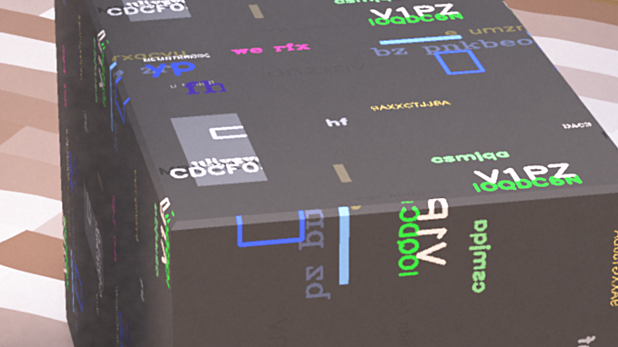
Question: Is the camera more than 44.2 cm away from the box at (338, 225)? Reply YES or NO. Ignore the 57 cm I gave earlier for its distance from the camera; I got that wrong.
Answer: NO

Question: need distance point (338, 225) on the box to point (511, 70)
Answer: About 5.2 cm

